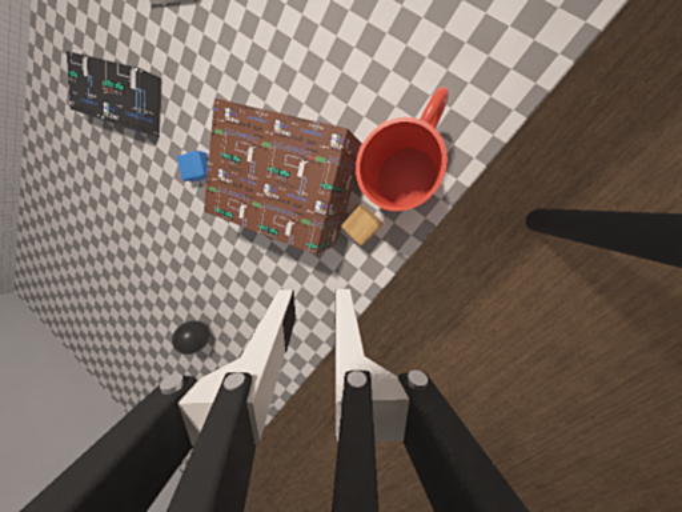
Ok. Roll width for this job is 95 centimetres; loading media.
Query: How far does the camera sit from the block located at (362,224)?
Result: around 26.5 centimetres
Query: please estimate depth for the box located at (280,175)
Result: around 24.7 centimetres
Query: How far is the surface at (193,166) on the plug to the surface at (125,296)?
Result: around 35.9 centimetres
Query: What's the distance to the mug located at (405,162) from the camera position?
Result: around 26.4 centimetres
